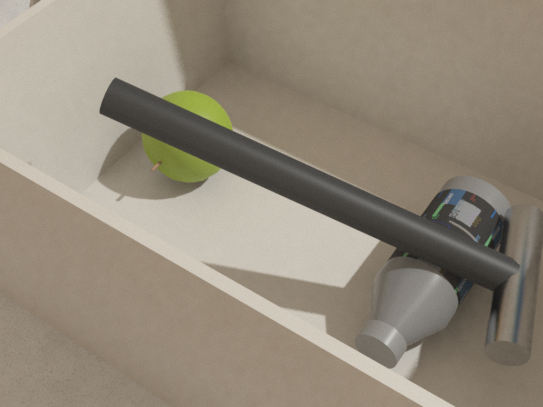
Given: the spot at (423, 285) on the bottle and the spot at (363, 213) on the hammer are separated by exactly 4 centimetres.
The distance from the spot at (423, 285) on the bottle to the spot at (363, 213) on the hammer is 4 centimetres.
